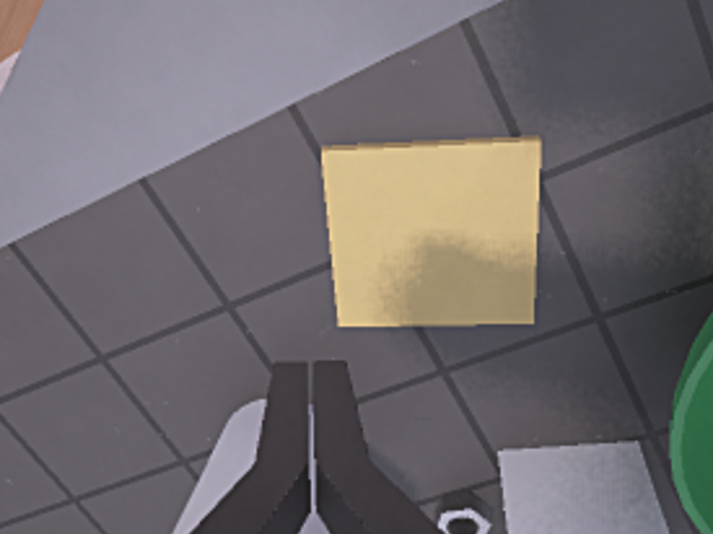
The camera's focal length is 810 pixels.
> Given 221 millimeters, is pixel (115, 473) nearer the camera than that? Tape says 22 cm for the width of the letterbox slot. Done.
no
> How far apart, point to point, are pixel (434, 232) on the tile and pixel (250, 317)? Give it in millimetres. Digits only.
75
